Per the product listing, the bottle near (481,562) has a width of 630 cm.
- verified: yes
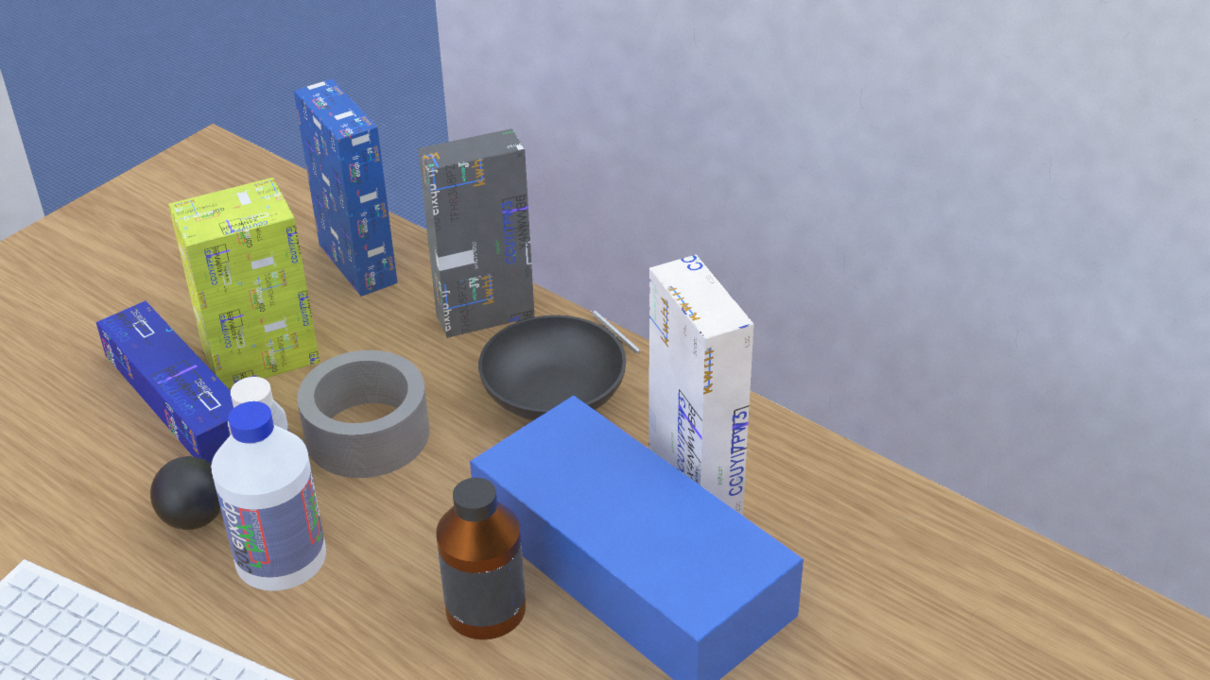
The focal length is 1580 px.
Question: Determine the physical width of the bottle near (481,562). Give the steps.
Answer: 630 cm can't be right, so I'll go by the picture.
Distance: about 110.0 cm
Edges: (440, 563), (521, 554)
Span in pixels = sqrt((521 - 440)^2 + (563 - 554)^2) = 81 px
Actual span = distance * span in pixels / focal length = 110.0 * 81 / 1580 = 5.6 cm
